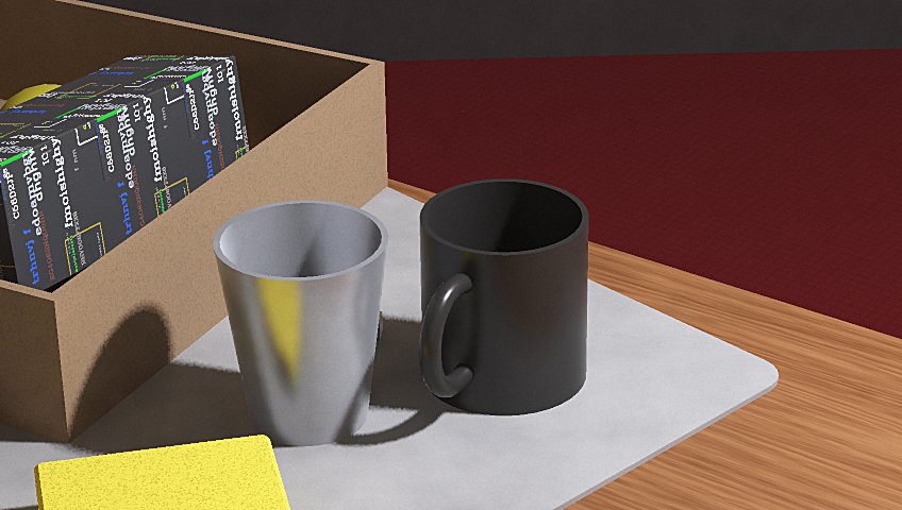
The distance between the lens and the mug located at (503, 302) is 43.4 inches.
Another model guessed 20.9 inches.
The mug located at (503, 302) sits 43.4 inches from the camera.
